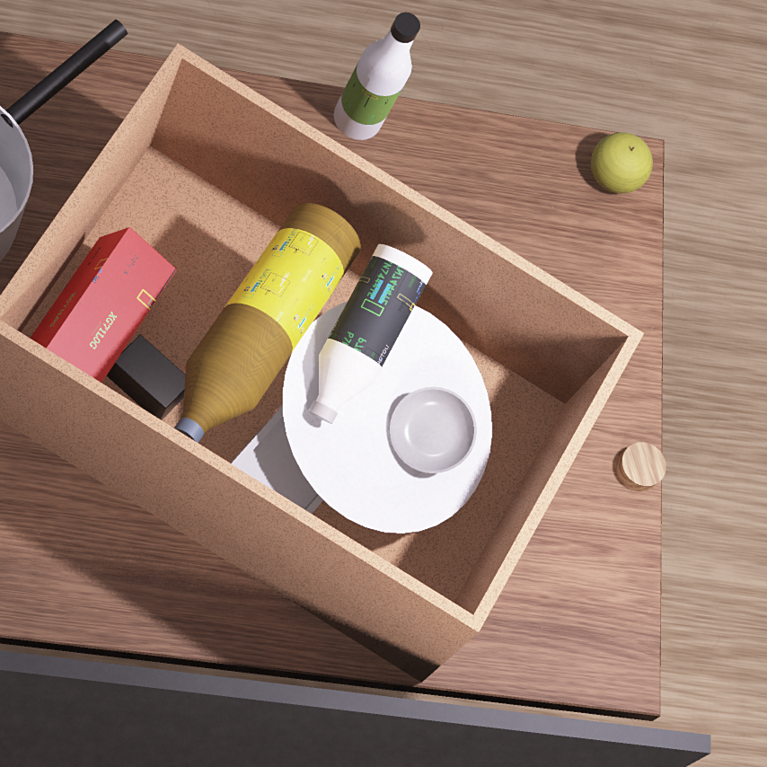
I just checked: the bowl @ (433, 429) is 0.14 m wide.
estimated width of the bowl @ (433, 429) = 0.14 m
